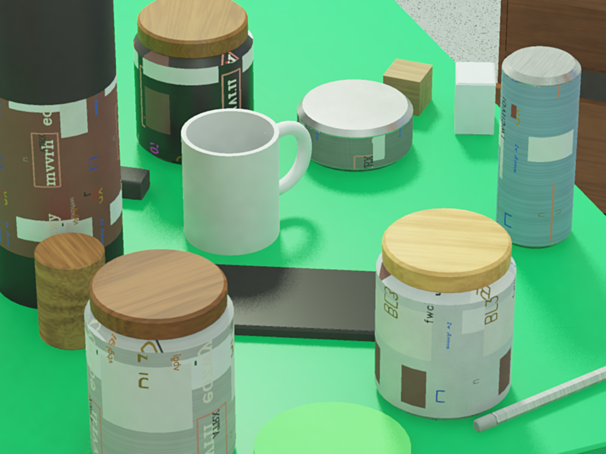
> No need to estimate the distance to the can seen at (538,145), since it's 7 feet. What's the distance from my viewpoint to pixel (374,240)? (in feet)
about 7 feet
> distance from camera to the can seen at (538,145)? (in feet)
7 feet
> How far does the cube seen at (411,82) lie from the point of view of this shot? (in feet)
about 8 feet
